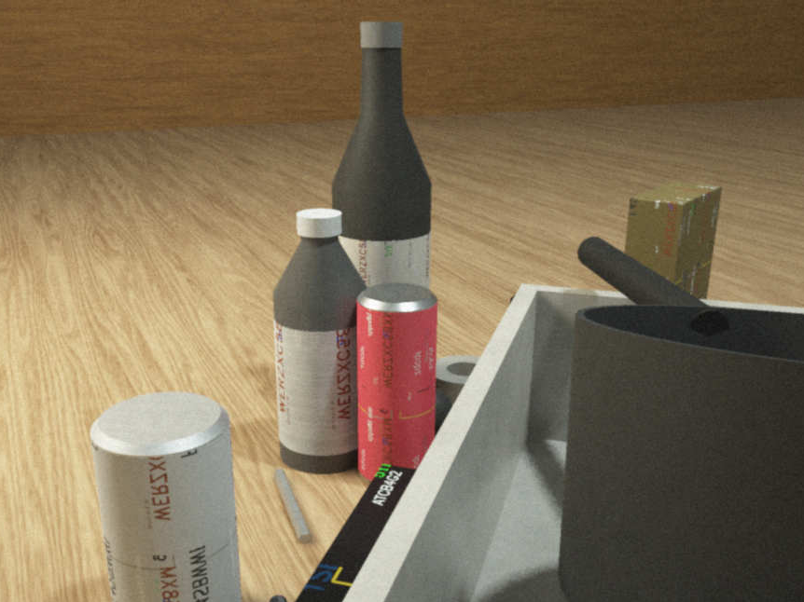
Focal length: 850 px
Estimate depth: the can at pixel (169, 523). about 0.397 meters
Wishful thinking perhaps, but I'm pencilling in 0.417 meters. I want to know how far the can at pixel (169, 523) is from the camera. about 0.397 meters
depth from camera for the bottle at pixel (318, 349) about 0.572 meters
